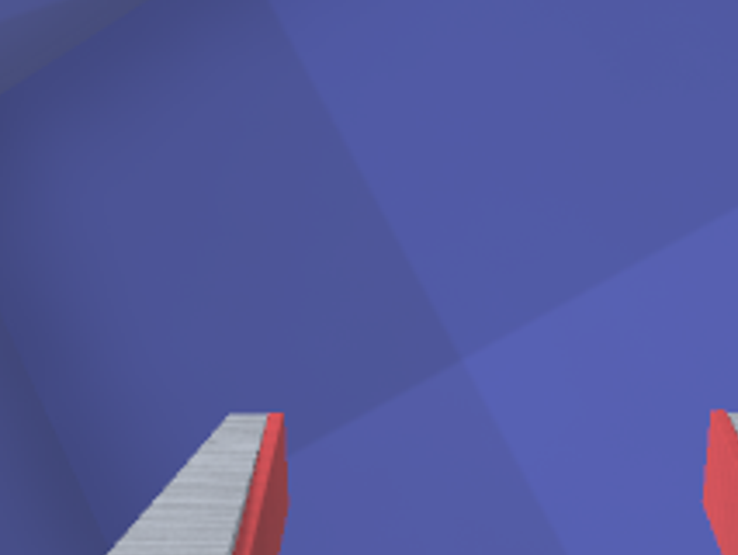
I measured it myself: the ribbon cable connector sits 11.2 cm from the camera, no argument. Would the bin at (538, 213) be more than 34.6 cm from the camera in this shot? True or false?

False

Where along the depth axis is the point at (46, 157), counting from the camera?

Around 31.3 cm

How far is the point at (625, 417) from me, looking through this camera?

Around 27.1 cm

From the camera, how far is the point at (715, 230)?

Around 26.3 cm

